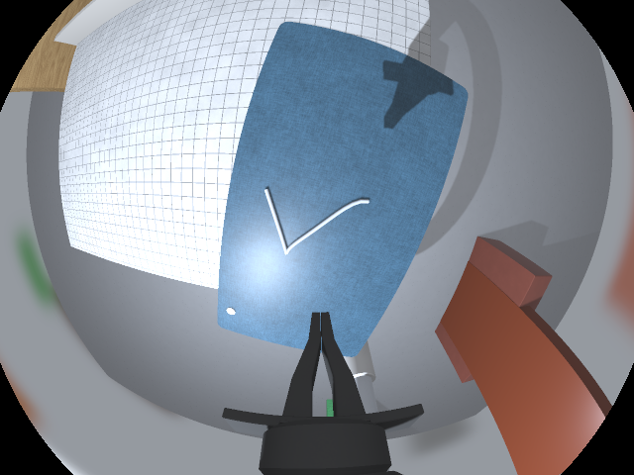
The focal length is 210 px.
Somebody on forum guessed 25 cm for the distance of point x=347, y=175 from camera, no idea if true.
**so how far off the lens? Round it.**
approximately 33 cm

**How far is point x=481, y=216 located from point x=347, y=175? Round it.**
approximately 126 cm

